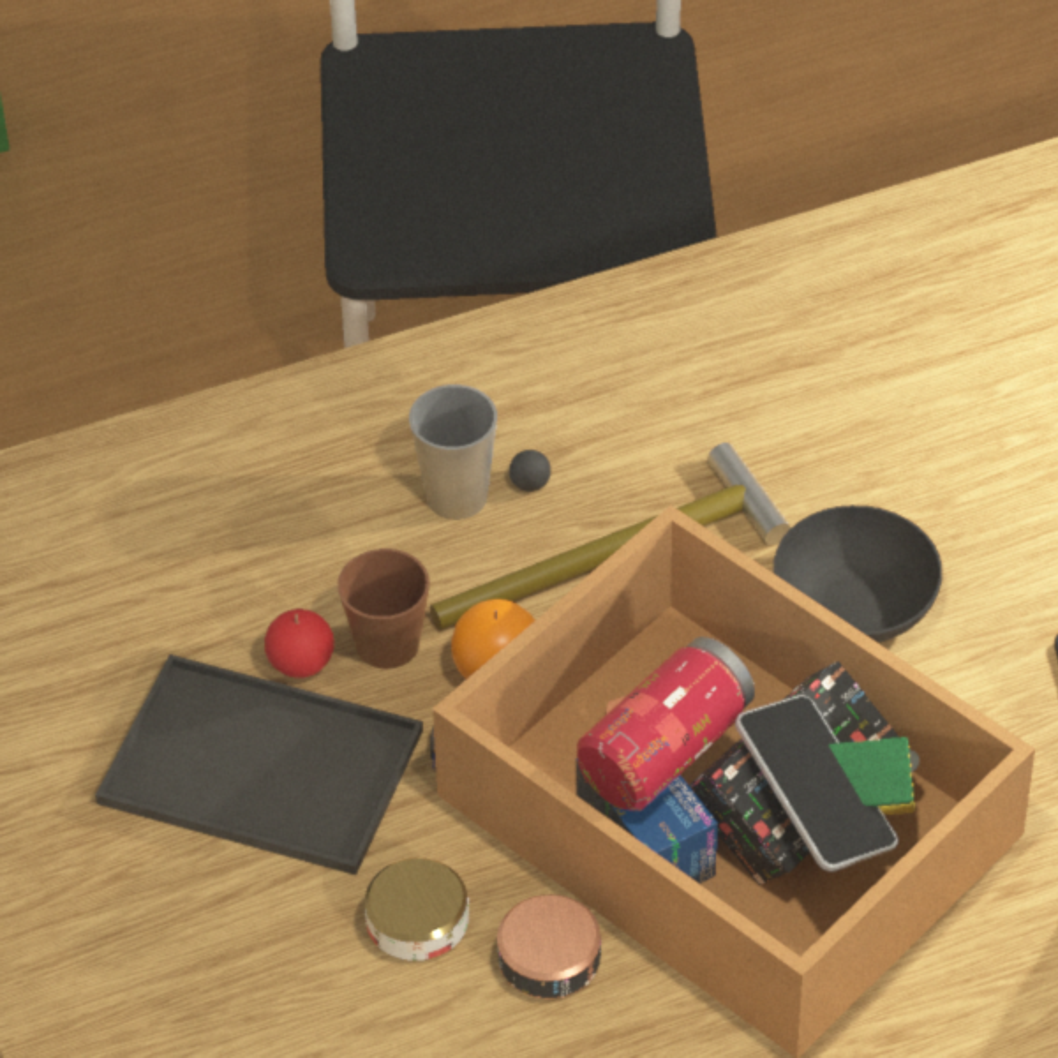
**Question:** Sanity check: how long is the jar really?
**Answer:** approx. 0.16m

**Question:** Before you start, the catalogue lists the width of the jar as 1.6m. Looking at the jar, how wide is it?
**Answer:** That 1.6m doesn't fit this picture. I'd estimate 0.08m.

